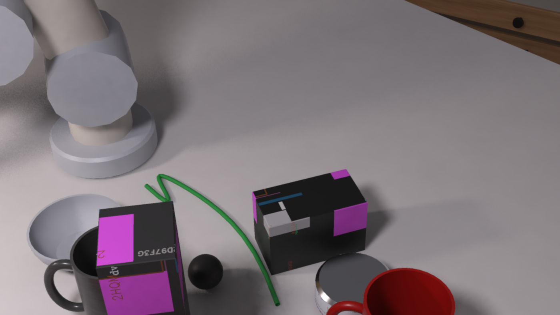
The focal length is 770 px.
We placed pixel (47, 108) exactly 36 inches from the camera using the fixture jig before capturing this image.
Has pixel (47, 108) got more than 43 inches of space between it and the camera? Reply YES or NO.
NO
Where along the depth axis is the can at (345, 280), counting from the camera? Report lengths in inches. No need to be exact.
About 26 inches
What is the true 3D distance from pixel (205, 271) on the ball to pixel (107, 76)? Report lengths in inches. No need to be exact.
About 9 inches
